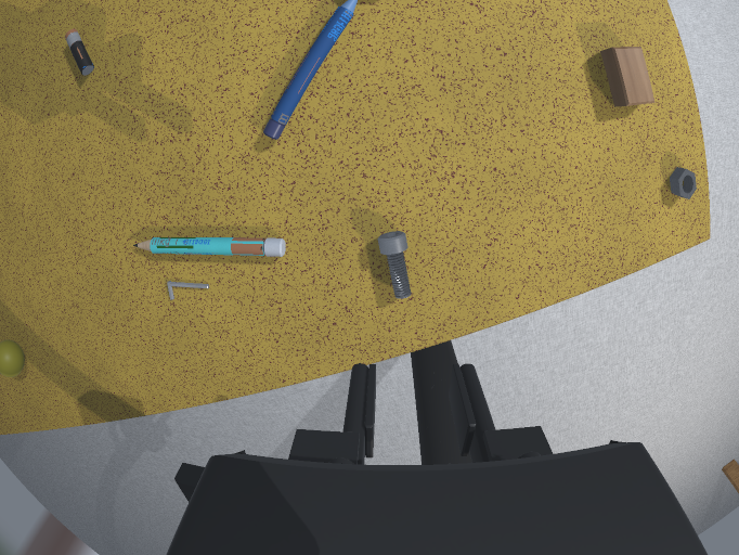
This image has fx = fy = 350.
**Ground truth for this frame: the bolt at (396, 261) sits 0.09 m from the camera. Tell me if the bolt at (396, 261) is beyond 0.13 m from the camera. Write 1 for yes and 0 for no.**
0

